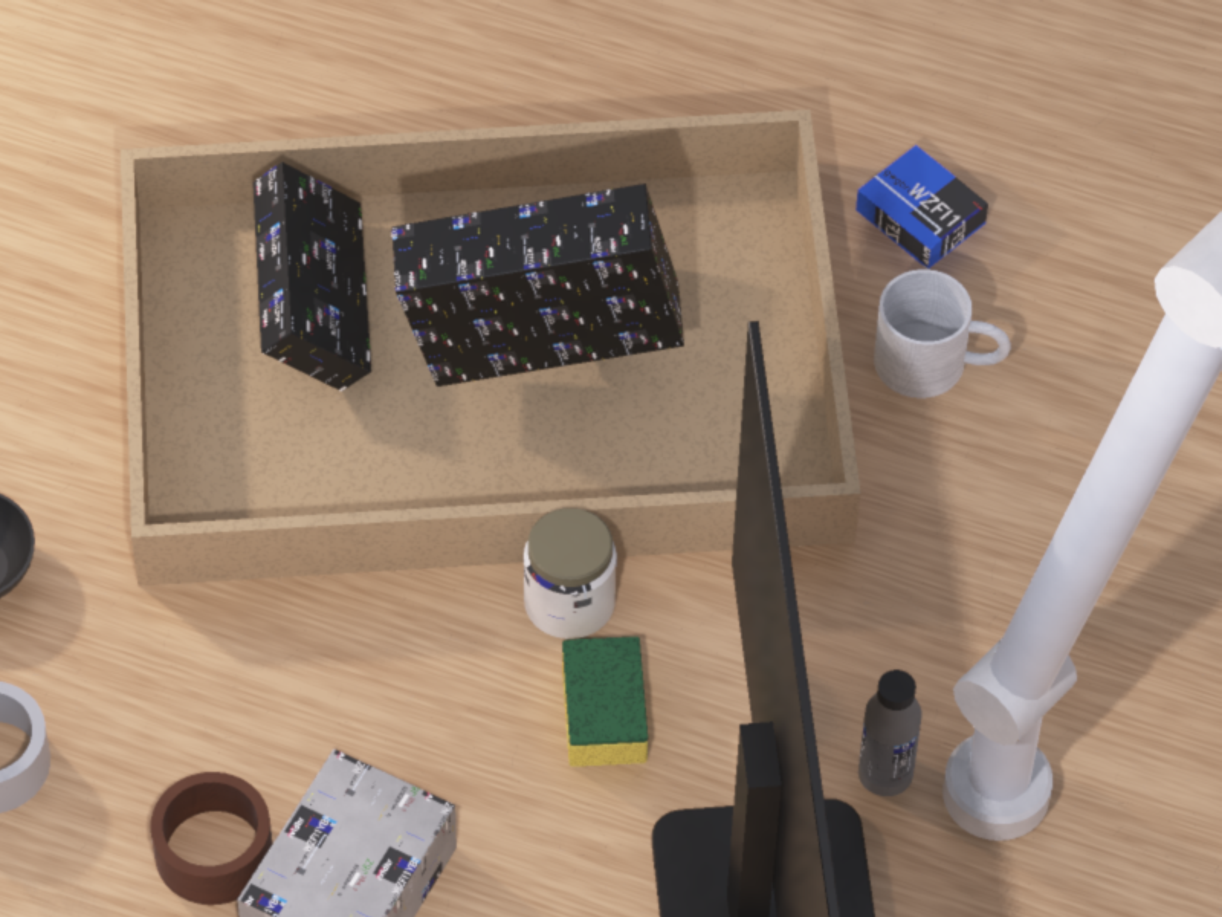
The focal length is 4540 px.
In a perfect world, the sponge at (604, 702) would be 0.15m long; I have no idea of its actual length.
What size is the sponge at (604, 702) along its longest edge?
0.11m.
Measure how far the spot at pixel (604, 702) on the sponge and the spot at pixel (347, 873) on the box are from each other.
0.27m.
